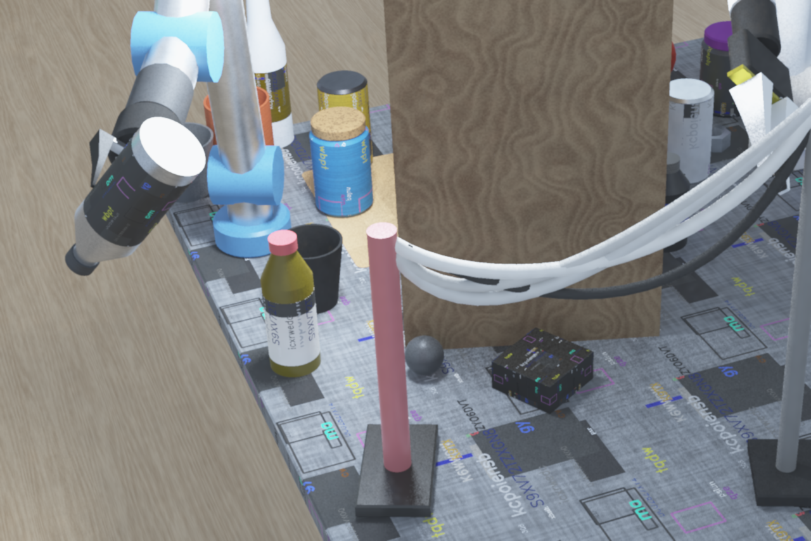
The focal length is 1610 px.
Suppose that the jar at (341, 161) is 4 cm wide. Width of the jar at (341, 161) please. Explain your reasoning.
True size: about 4.0 cm, as given
So the width is 4.0 cm.
